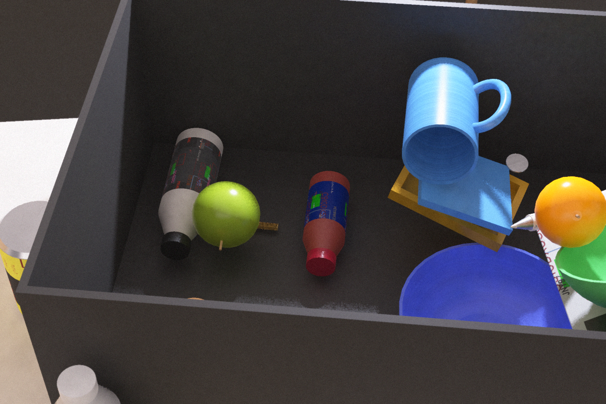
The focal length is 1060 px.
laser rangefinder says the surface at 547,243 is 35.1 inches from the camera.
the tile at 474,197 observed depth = 35.9 inches
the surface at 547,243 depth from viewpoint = 35.1 inches
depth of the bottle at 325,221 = 37.8 inches
